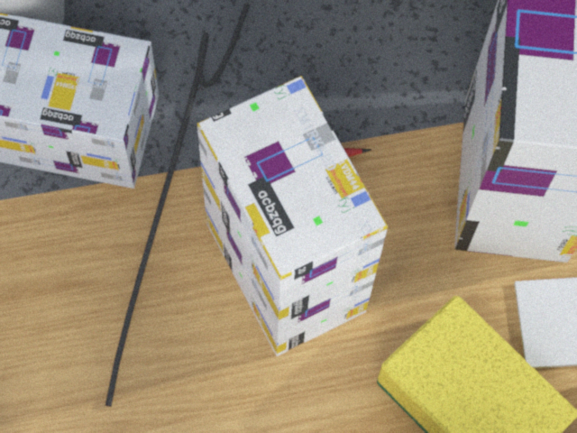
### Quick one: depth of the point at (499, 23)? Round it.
It's roughly 76 cm from the lens.

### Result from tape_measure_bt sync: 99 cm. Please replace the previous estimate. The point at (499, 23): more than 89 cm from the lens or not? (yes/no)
yes

